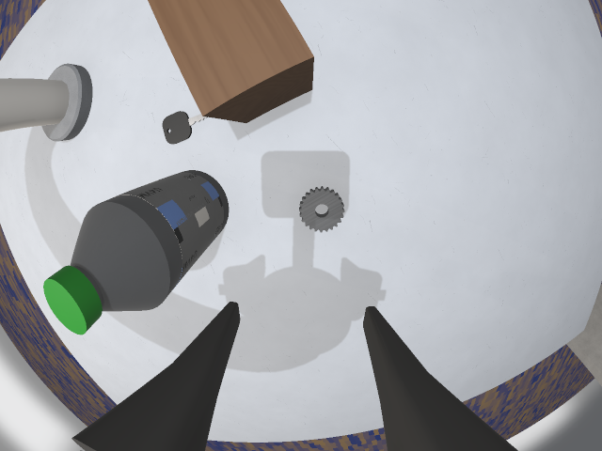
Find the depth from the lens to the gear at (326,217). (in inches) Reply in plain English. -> 8.6 in or so.
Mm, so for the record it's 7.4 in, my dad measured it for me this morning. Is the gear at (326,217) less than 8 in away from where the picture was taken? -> yes
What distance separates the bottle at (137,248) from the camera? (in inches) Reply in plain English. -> The depth is 3.7 in.
